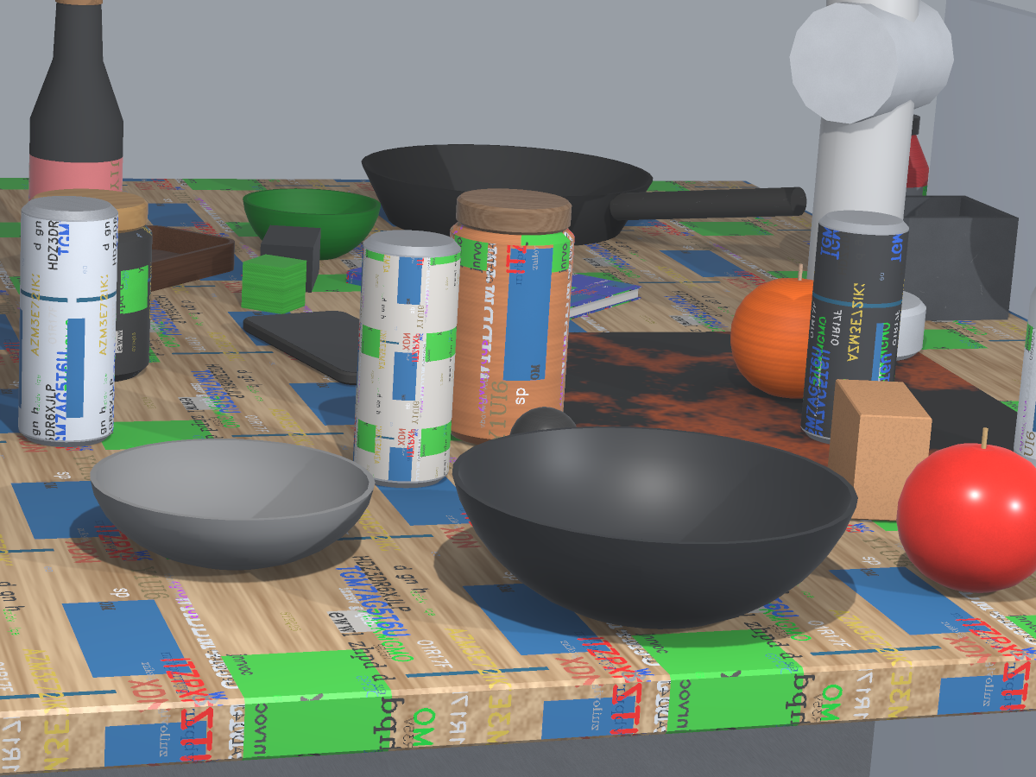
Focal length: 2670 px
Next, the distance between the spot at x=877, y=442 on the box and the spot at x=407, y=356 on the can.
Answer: 0.26 m
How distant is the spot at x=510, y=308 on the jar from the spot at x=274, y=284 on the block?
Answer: 0.36 m
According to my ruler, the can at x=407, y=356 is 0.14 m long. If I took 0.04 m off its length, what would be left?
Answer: 0.1 m
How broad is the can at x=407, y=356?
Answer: 0.05 m
